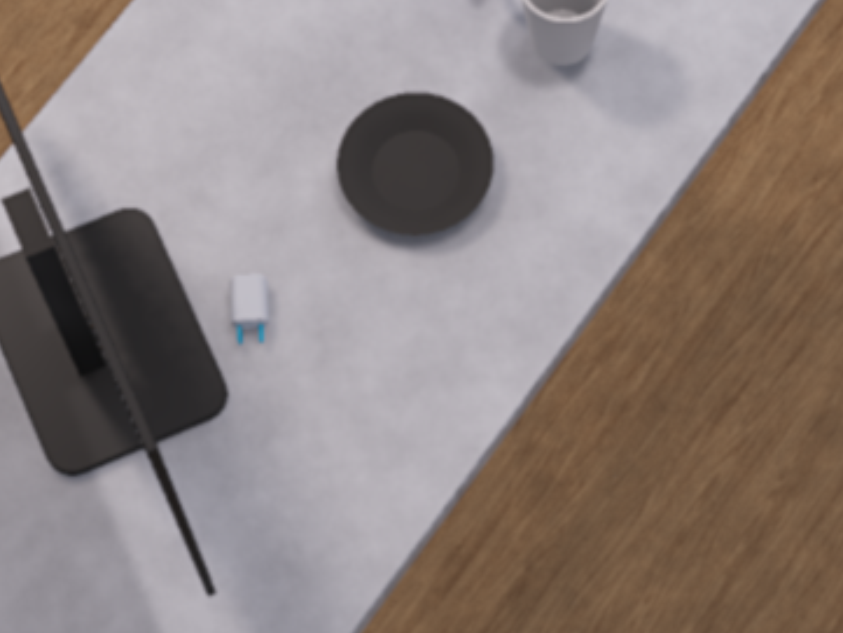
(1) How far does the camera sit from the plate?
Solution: 2.26m
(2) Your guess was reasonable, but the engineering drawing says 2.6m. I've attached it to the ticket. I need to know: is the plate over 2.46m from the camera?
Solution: yes
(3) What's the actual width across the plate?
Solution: 0.16m
